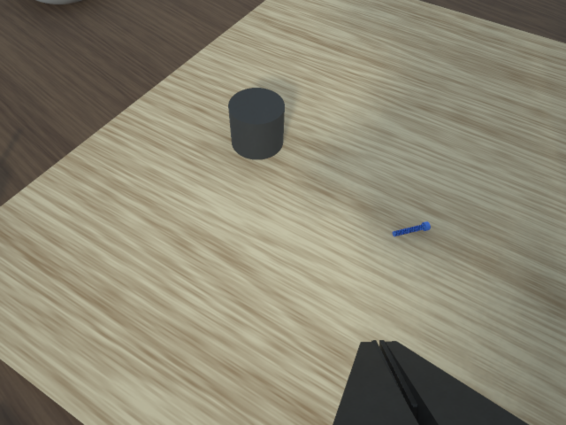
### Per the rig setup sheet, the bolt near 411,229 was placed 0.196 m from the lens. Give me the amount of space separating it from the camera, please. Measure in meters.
The distance between the lens and the bolt near 411,229 is 0.196 m.

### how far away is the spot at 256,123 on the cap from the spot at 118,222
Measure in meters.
Going straight from the spot at 256,123 on the cap to the spot at 118,222 covers 0.08 m.

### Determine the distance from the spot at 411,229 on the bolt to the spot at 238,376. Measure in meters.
The straight-line distance between the spot at 411,229 on the bolt and the spot at 238,376 is 0.1 m.

